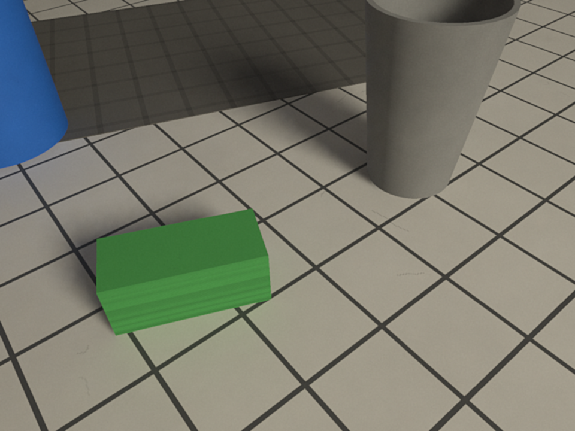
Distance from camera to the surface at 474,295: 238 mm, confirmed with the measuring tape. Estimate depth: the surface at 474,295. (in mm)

I'll go with the given 238 millimetres.

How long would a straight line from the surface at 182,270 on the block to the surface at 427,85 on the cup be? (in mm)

Straight line: 142 millimetres.

